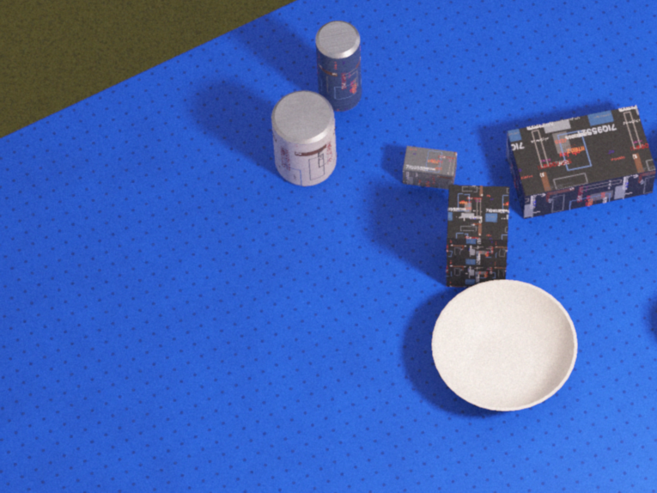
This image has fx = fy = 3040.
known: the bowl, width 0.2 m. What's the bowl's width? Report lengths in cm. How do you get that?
Real size ≈ 20.0 cm (from the question)
Answer: 20.0 cm
